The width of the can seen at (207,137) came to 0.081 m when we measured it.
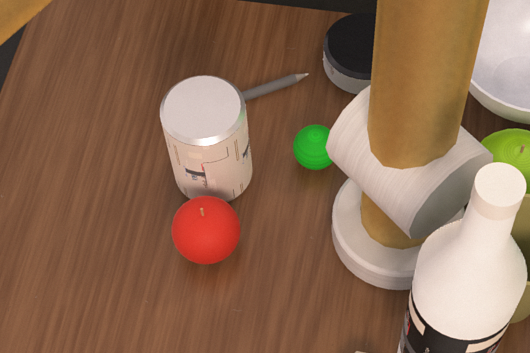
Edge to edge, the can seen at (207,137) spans 0.081 m.
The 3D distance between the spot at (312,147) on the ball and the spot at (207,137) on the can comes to 0.134 m.
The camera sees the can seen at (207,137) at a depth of 0.899 m.
